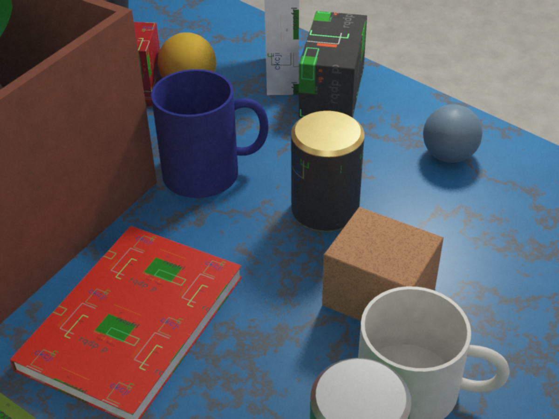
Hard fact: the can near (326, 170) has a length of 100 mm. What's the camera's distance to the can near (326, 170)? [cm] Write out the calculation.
Actual size = 10.0 cm, as given
Endpoints: (327, 111), (327, 231)
Size in pixels = 231 − 111 = 120 px
Focal length ≈ 850 px
Depth = focal length × actual size / size in pixels = 850 × 10.0 / 120 = 70.8 cm
